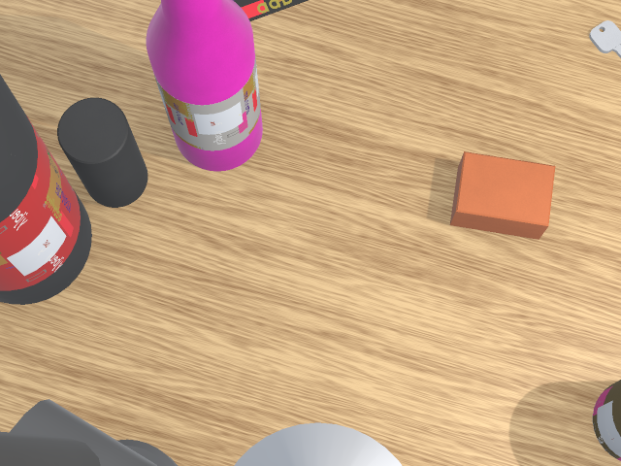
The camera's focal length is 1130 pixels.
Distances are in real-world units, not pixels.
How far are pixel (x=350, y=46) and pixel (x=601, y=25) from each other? about 173mm
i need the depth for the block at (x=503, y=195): about 715mm
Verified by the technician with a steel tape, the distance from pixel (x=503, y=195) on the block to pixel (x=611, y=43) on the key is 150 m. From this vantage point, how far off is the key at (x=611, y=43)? about 776mm
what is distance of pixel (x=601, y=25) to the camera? about 780mm
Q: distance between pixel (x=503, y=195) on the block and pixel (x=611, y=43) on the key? About 150mm, going by the photo. Is 150 m a typo?
